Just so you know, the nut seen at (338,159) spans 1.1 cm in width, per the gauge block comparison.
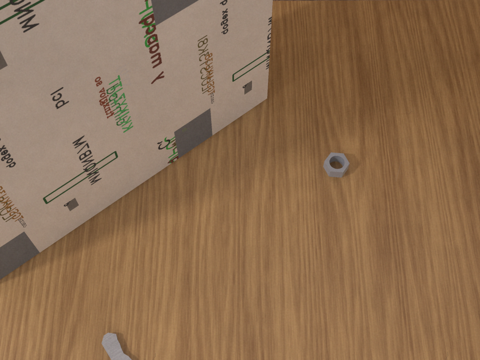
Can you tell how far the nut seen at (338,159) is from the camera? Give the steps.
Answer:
True size ≈ 1.1 cm (your figure)
Edge pixels: (324, 163), (348, 166)
Apparent size = √((348 - 324)² + (166 - 163)²) = 24 px
Focal length ≈ 650 px
Depth = focal length · true size / apparent size = 650 · 1.1 / 24 = 29.8 cm
